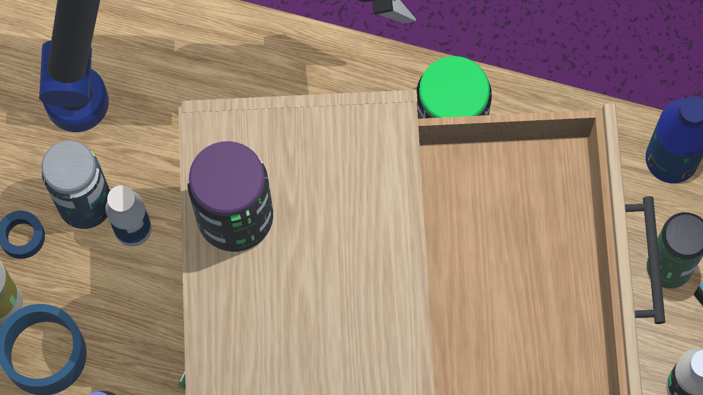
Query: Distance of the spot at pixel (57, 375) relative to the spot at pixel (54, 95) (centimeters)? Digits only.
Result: 31
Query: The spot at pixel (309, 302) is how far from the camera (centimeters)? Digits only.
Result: 203
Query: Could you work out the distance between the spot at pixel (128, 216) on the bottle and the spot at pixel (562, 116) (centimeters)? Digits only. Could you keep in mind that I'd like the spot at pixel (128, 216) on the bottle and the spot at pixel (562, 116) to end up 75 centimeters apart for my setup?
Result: 50
